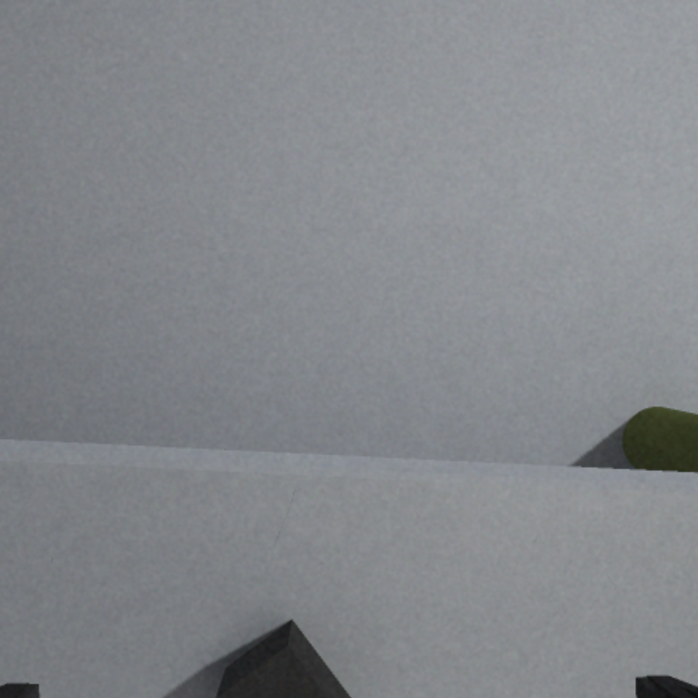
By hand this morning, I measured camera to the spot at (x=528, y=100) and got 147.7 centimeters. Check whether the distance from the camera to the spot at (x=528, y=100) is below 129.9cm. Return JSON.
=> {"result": false}
